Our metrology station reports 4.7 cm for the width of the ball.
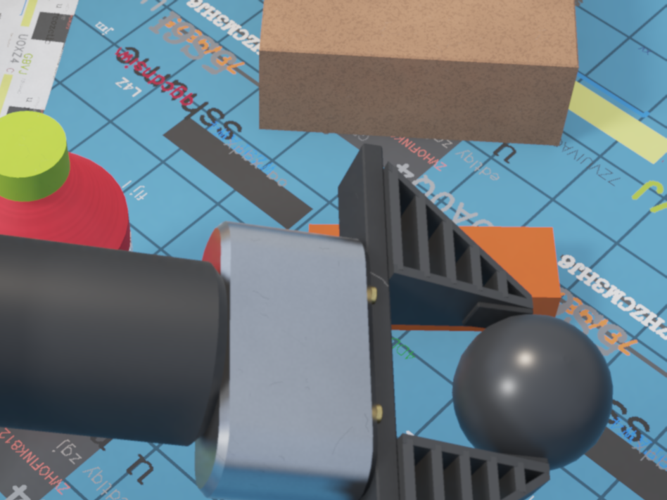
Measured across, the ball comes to 4.7 cm.
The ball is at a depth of 44.2 cm.
